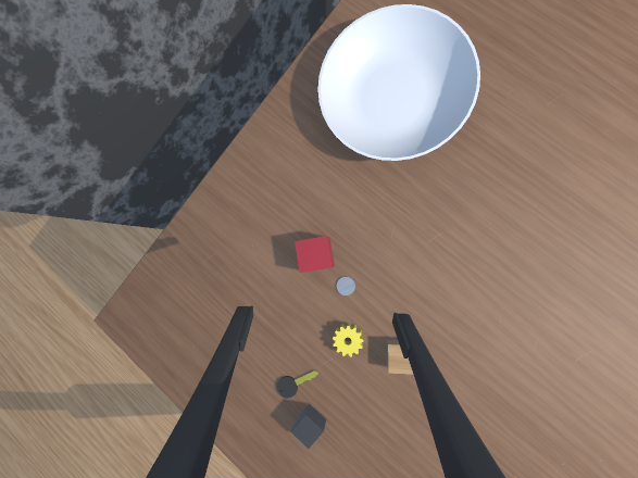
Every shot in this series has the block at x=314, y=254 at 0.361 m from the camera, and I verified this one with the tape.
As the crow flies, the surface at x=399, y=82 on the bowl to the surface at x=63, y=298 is 1.514 m.
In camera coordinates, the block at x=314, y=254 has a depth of 0.361 m.
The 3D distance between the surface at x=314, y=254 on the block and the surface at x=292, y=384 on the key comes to 0.168 m.
